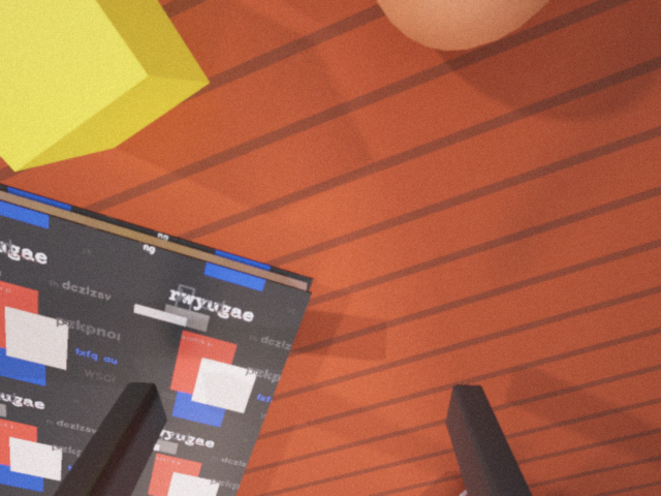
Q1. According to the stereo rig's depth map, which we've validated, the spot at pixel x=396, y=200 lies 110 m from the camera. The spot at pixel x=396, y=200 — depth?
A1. Roughly 106 millimeters. The 110 m figure must have the wrong number or unit.

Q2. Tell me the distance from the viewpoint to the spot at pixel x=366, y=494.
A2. around 163 millimeters

